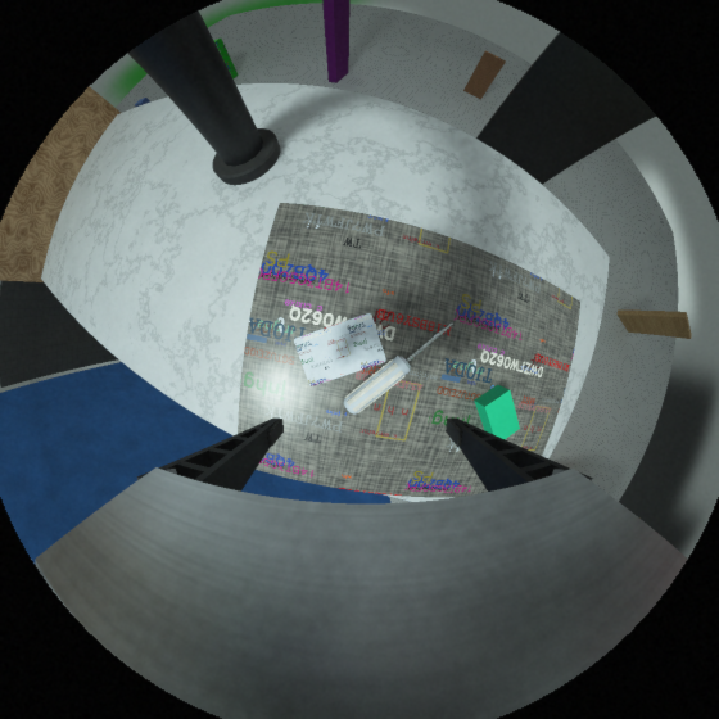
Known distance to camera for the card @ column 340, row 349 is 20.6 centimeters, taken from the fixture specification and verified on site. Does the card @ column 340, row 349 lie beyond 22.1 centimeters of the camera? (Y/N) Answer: N.
